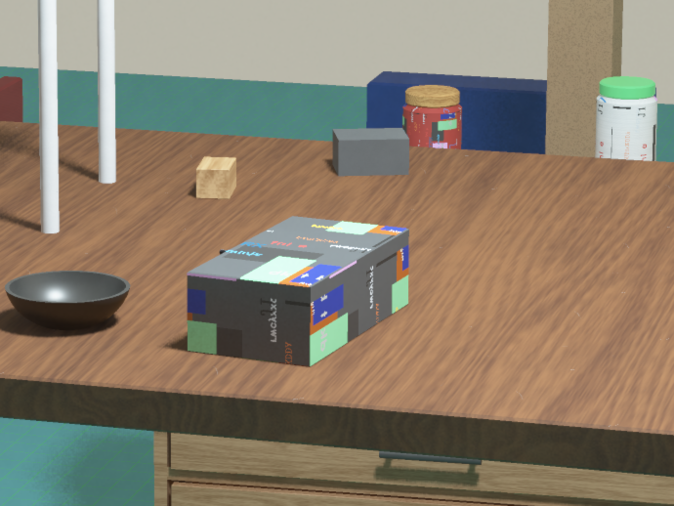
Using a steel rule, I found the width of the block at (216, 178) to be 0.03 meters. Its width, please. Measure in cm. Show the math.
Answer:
Physical size ≈ 3.0 cm (given)
So the width is 3.0 cm.
